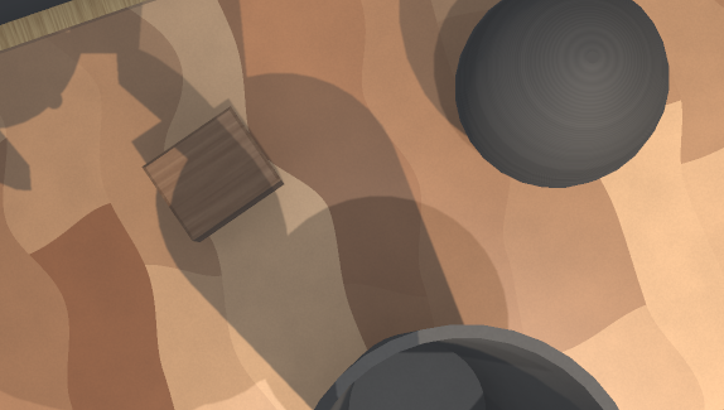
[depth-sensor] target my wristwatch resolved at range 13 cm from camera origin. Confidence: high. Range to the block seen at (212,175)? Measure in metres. Roughly 0.258 m.
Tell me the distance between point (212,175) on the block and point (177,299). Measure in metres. My estimate is 0.05 m.
